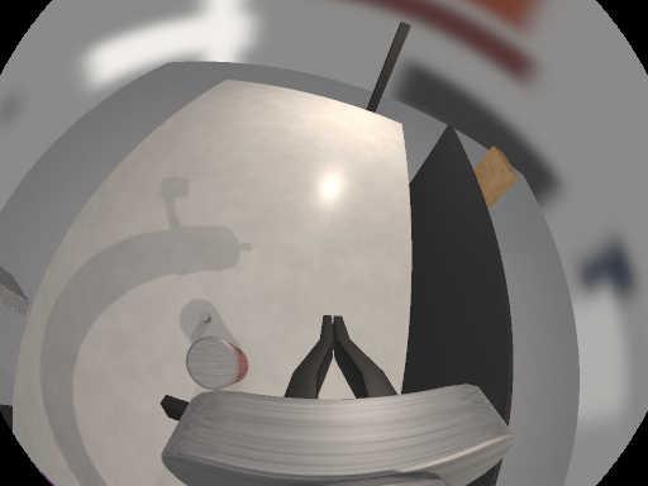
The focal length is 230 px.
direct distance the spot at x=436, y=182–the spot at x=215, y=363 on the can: 97.3 centimeters
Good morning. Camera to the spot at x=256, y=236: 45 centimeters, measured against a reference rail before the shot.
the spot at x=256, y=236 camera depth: 45 centimeters
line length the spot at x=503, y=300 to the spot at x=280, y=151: 68.8 centimeters
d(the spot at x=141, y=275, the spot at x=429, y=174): 112 centimeters
